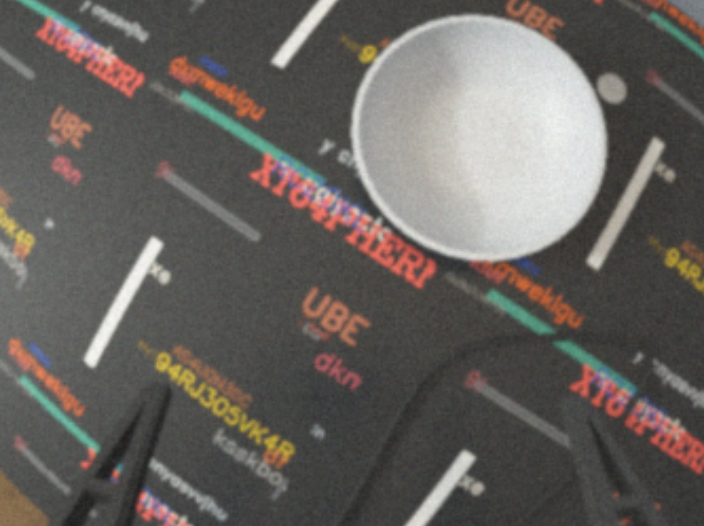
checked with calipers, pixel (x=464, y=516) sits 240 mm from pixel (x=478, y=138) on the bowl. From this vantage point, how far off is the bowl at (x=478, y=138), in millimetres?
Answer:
305 mm
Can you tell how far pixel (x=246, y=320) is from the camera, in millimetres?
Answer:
317 mm
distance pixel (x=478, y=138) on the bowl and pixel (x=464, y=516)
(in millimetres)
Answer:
240 mm
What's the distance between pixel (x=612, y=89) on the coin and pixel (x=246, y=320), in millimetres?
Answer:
283 mm
